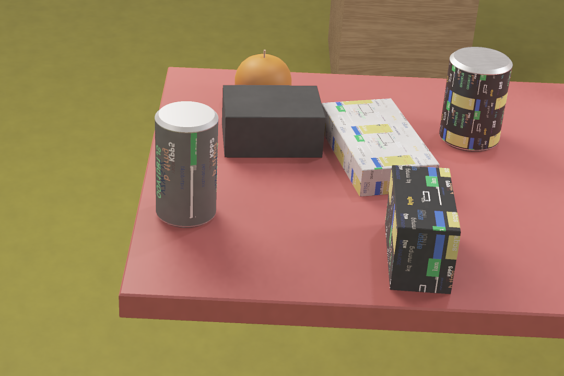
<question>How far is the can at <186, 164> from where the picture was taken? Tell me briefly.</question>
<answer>The camera is 1112 mm from the can at <186, 164>.</answer>
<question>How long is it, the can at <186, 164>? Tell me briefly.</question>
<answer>Roughly 134 mm.</answer>
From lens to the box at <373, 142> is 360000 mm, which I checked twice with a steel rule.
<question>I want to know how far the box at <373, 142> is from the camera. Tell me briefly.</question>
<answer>360000 mm can't be right. It looks like about 1259 mm.</answer>
